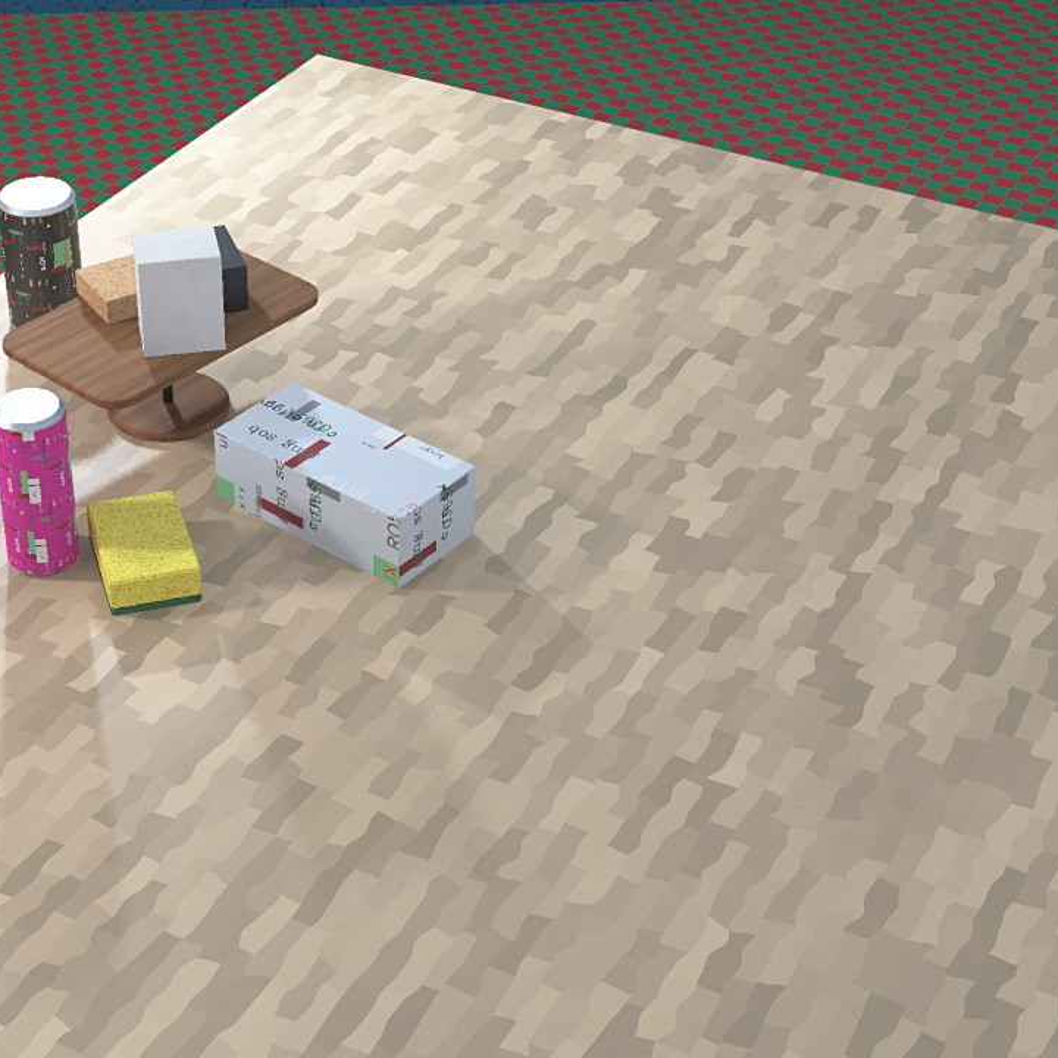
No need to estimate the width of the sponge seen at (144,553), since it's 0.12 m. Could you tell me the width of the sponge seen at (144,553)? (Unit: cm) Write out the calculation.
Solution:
Physical size ≈ 12.0 cm (given)
No estimate is needed, so the answer is 12.0 cm.
